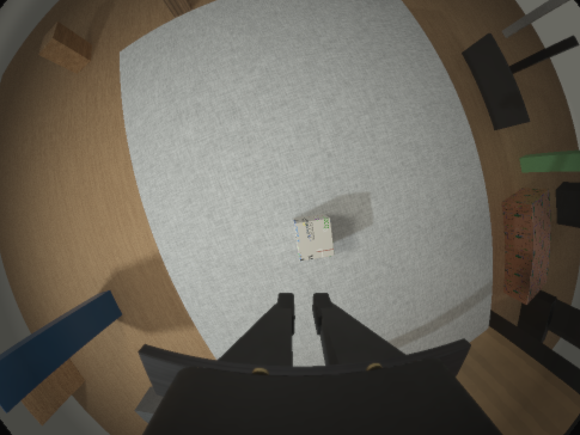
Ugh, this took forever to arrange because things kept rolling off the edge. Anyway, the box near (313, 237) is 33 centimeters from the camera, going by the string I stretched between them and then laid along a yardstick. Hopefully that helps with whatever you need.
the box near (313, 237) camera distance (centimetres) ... 33
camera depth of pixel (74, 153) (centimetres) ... 84
